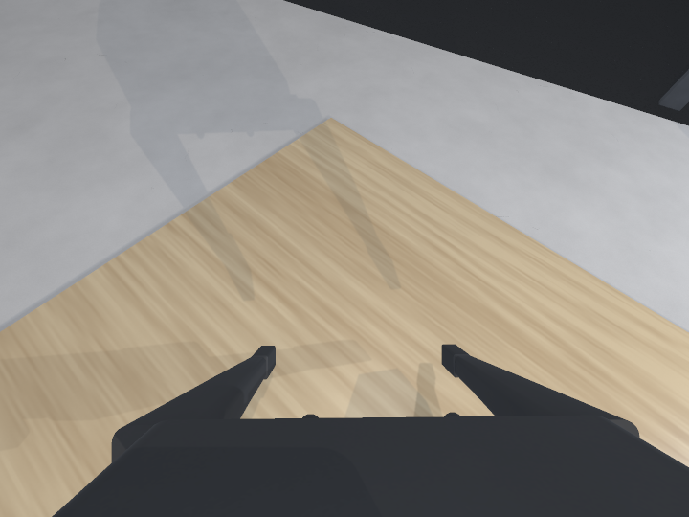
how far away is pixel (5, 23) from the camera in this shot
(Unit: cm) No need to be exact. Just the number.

37

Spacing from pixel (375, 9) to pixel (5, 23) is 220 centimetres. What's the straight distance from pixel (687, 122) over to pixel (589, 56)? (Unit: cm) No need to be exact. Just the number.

64

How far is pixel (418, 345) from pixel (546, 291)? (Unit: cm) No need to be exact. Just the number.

10

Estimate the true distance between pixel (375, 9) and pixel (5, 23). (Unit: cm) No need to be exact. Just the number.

220

